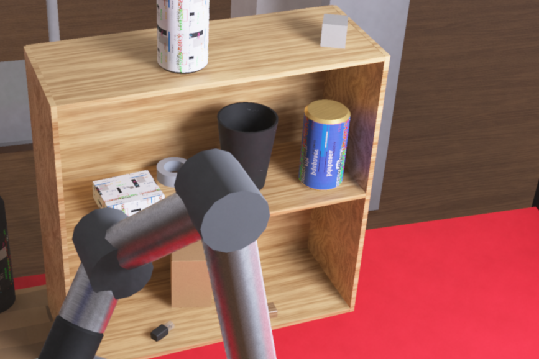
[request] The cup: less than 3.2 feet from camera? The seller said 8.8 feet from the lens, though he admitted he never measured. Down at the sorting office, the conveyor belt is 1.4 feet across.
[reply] no
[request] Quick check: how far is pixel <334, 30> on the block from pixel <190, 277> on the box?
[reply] 1.5 feet
